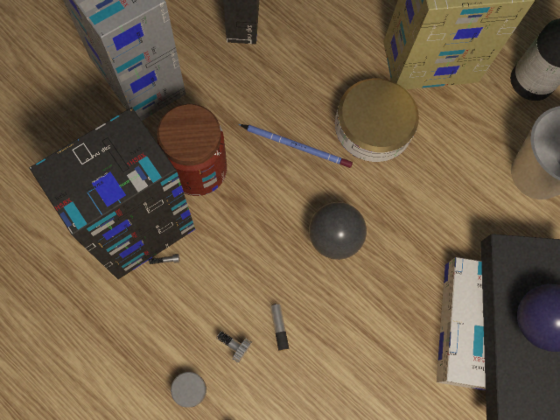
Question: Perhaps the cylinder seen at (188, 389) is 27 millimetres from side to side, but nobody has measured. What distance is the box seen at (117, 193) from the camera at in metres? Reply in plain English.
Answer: Estimated at 0.473m.

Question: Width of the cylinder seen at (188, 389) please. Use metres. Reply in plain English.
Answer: 0.032m or so.

